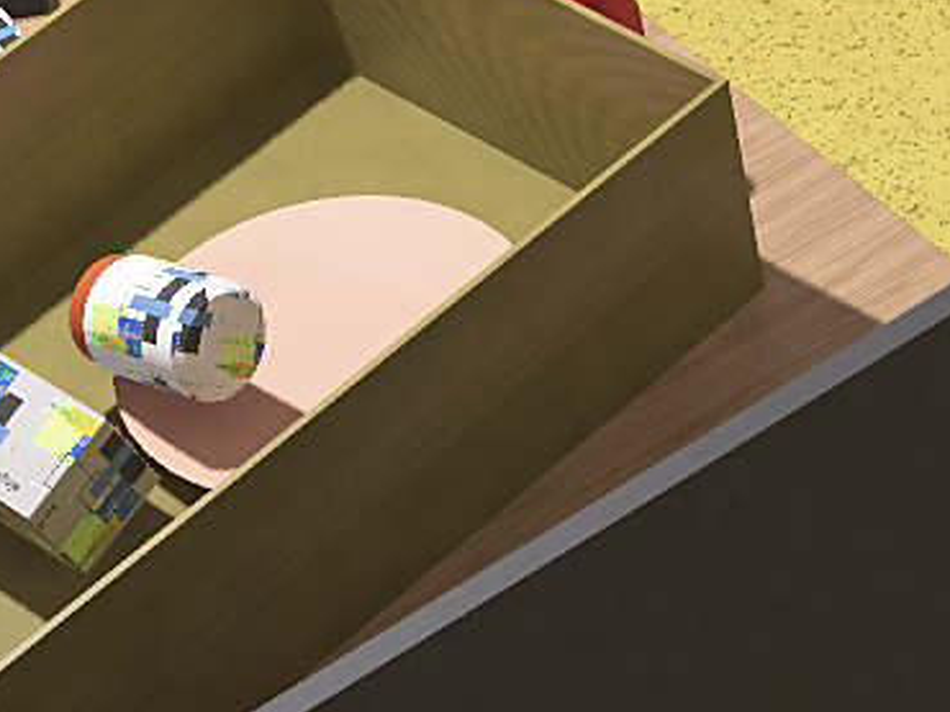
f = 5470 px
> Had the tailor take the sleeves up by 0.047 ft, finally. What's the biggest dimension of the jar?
It's about 0.4 ft long.
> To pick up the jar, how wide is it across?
That'd be about 0.2 ft.
